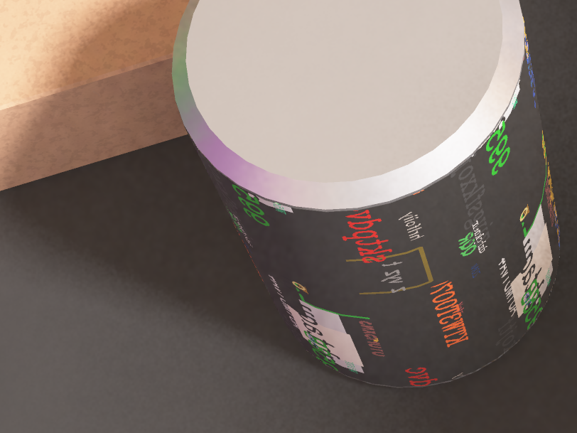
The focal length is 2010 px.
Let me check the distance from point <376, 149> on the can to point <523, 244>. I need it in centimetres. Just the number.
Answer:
6.8
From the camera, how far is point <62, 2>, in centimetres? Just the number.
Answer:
51.6
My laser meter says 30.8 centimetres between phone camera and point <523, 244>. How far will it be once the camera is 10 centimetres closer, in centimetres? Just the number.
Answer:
20.8
